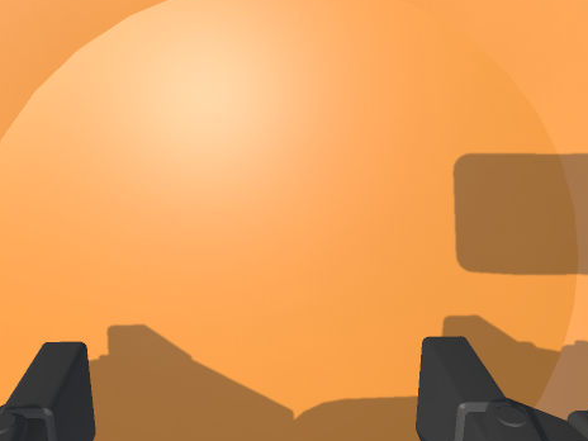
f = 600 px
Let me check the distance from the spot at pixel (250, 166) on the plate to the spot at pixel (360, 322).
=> 1.9 in
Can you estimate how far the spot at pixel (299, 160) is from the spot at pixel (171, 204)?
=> 1.3 in
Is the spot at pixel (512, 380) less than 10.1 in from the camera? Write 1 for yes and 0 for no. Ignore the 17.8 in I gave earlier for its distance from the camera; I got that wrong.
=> 1
